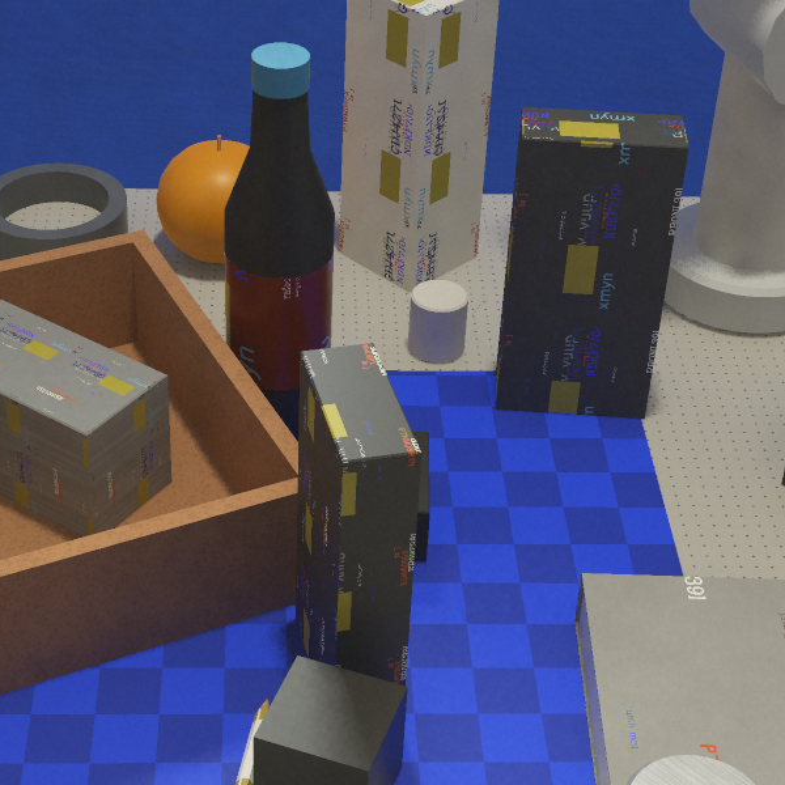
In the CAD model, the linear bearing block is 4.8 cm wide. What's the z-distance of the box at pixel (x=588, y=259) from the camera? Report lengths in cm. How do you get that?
Actual size ≈ 8.8 cm
Opposite edges: (508, 254), (667, 270)
Size in the image = √((667 − 508)² + (270 − 254)²) = 160 px
Focal length ≈ 1790 px
Distance = focal length × actual size / size in the image = 1790 × 8.8 / 160 = 98.5 cm
